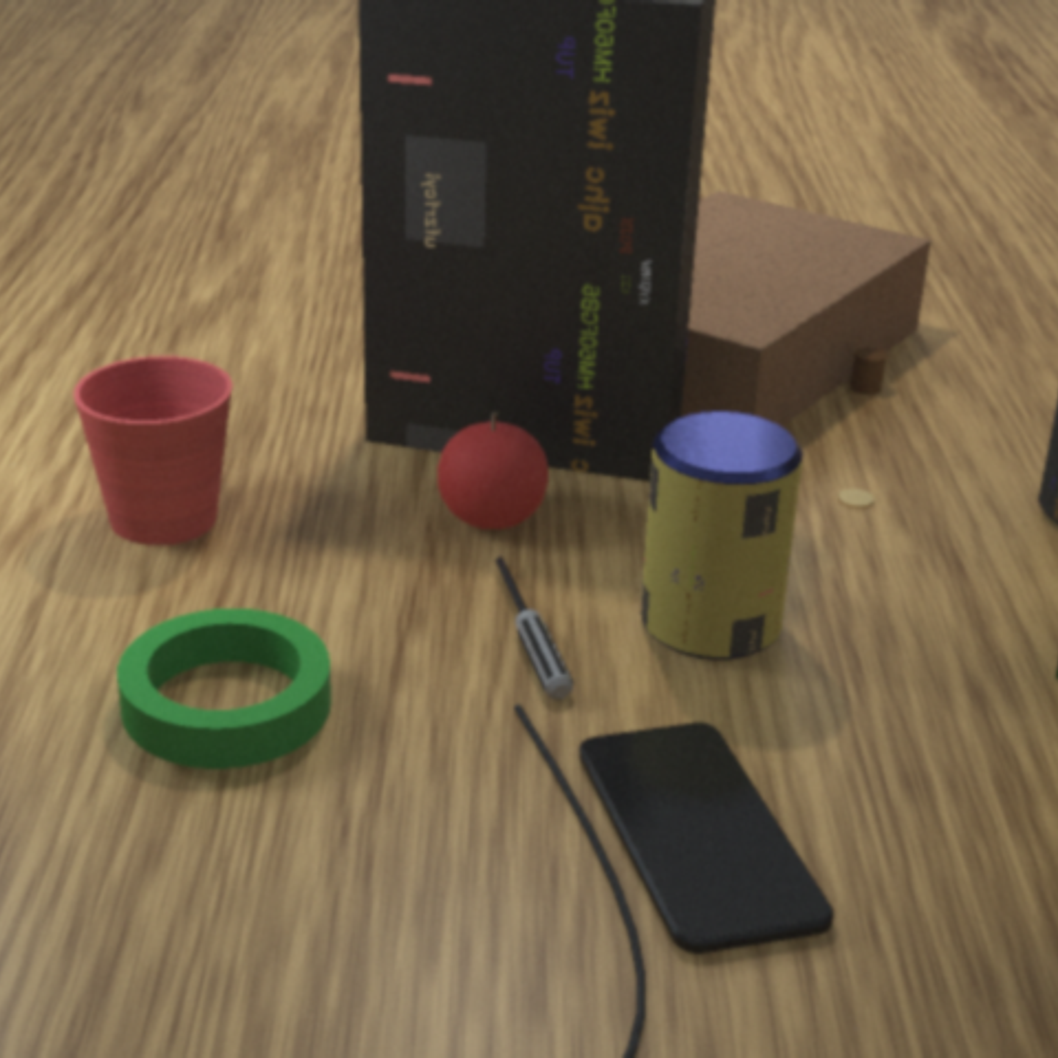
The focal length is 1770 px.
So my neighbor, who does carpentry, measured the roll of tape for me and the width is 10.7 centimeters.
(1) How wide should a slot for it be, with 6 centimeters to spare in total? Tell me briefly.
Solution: That would be 16.7 centimeters.
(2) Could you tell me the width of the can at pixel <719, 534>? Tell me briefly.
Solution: 7.6 centimeters
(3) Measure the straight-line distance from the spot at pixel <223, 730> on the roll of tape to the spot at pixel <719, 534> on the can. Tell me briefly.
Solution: 27.6 centimeters
